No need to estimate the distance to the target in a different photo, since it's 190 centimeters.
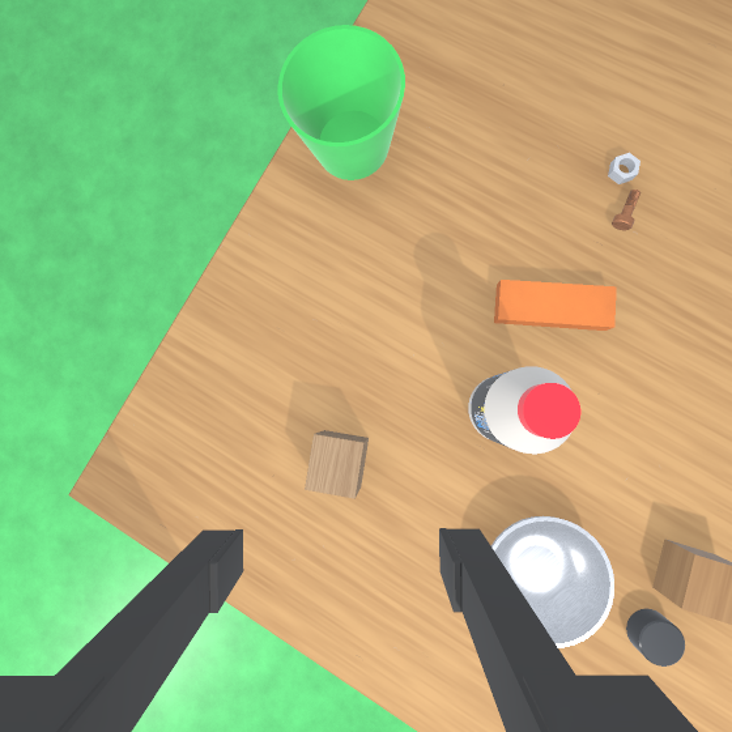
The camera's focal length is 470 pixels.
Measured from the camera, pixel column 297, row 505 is 38.2 centimeters away.
